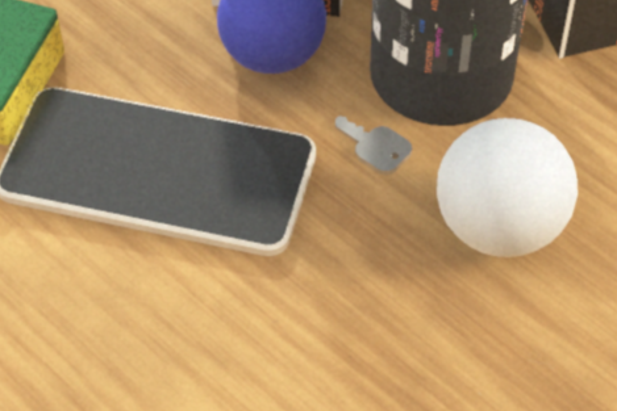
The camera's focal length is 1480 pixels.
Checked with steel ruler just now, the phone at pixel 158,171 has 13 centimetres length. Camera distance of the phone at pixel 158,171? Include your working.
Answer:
Physical span ≈ 13.0 cm (as stated)
Opposite edges: (13, 139), (301, 198)
Span in the image = √((301 - 13)² + (198 - 139)²) = 294 px
Depth = focal length × physical span / span in the image = 1480 × 13.0 / 294 = 65.4 cm
